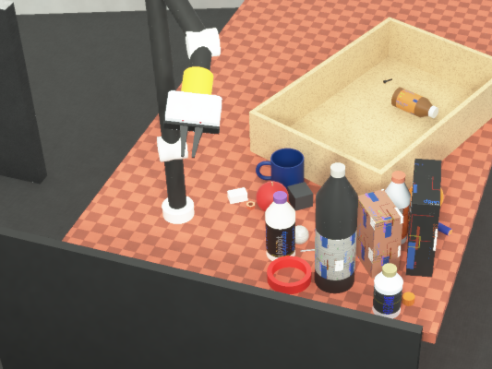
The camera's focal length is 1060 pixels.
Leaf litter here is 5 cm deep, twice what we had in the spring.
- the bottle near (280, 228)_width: 6 cm
